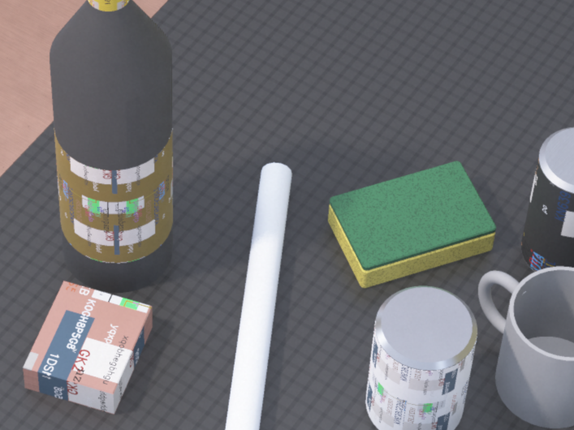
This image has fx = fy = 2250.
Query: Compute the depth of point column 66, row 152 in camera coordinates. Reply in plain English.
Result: Point column 66, row 152 has a depth from the camera of 1.65 metres.
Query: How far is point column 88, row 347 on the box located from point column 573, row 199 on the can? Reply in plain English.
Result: Going straight from point column 88, row 347 on the box to point column 573, row 199 on the can covers 0.38 metres.
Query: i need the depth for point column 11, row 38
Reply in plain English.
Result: The camera sees point column 11, row 38 at a depth of 2.88 metres.
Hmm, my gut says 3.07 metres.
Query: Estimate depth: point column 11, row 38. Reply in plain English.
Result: In camera coordinates, point column 11, row 38 has a depth of 2.88 metres.
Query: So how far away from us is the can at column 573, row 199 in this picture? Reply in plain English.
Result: The camera depth at the can at column 573, row 199 is 1.7 metres.
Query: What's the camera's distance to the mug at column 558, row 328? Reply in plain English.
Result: The depth of the mug at column 558, row 328 is 1.74 metres.
